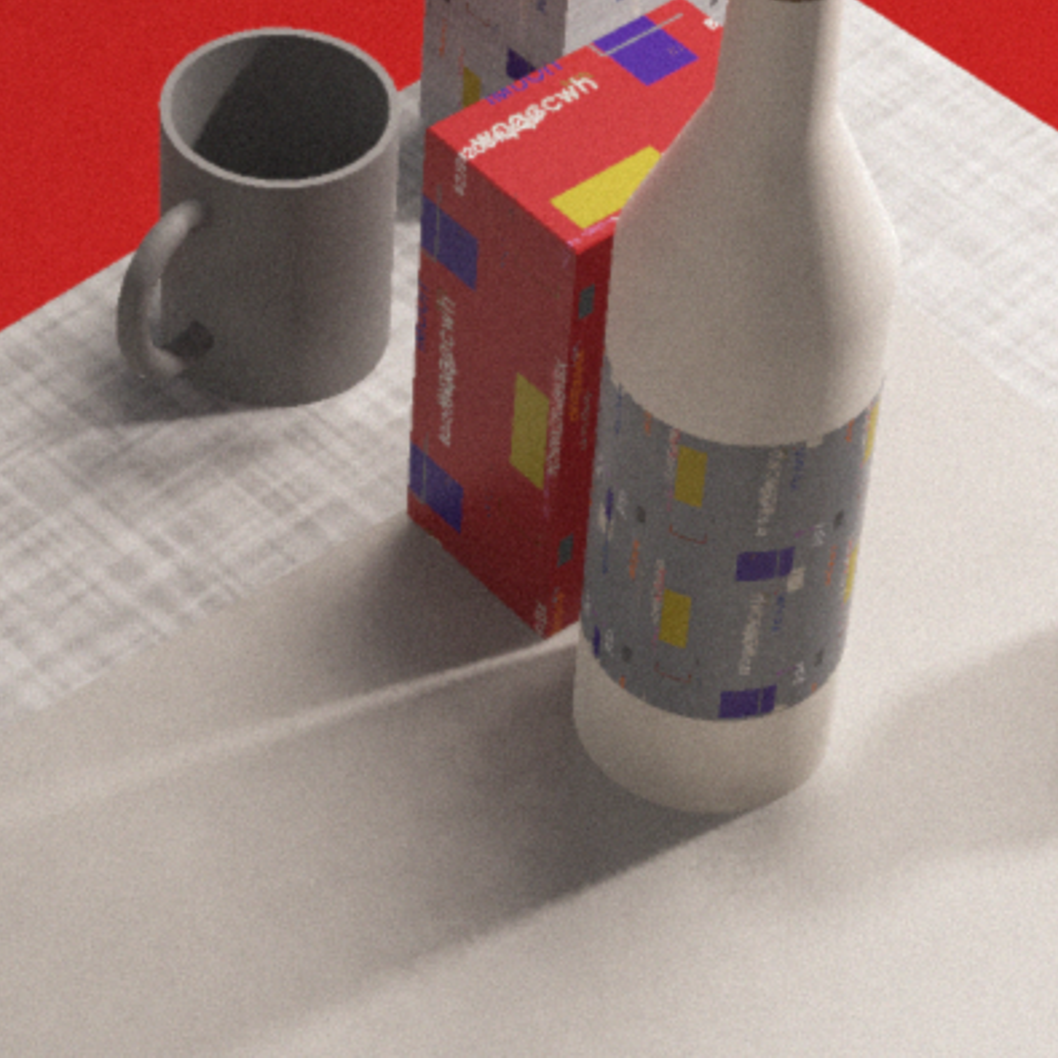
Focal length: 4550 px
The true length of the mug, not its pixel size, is 0.12 m.
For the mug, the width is 0.07 m.
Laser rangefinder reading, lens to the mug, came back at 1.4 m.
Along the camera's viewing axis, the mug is 1.4 m out.
